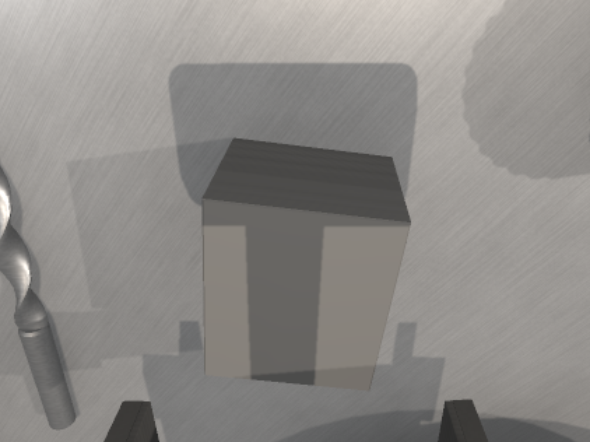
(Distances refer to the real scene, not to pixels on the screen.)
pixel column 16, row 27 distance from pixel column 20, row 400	12.7 cm
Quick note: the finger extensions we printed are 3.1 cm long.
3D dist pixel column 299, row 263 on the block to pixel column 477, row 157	5.6 cm
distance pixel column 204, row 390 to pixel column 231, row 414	1.5 cm
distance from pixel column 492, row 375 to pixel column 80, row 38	15.2 cm
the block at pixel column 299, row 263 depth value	9.7 cm
